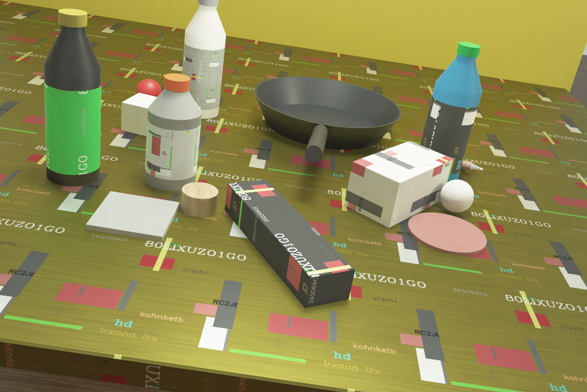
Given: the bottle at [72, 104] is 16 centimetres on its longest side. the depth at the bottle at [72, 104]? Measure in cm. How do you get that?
Actual span ~ 16.0 cm, as given
Edges: (72, 8), (72, 186)
Span in pixels = 186 - 8 = 178 px
Focal length ~ 660 px
Distance from the camera = focal length * actual span / span in pixels = 660 * 16.0 / 178 = 59.3 cm
